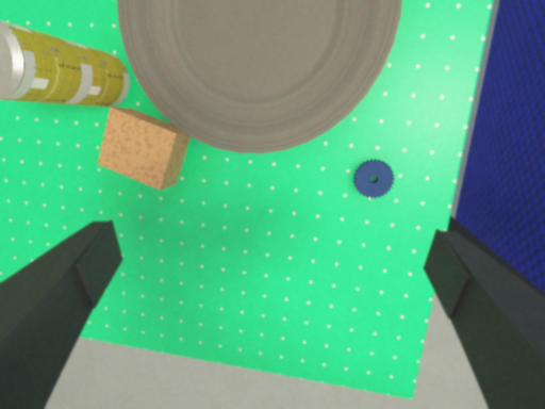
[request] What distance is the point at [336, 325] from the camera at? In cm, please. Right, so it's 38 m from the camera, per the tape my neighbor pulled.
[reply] I think there's been a mix-up: it looks like 38 centimeters, not 38 m.
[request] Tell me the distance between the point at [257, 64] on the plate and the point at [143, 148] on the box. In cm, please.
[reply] 13.4 centimeters
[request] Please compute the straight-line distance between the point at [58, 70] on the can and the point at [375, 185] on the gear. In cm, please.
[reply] 27.9 centimeters
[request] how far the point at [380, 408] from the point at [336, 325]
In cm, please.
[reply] 125.4 centimeters
